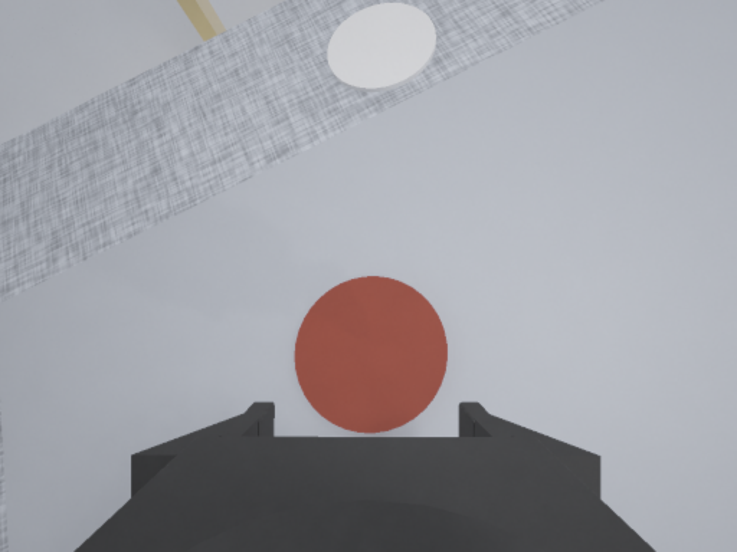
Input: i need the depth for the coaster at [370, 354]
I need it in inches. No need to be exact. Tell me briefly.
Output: It's roughly 9 in from the lens.
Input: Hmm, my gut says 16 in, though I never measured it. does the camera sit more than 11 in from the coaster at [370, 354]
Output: no
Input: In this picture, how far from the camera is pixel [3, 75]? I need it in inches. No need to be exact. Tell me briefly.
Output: Roughly 75 in from the viewpoint.
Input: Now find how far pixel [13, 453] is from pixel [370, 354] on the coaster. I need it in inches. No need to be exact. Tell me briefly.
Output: 10 in
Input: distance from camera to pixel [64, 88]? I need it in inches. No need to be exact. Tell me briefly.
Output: About 70 in.
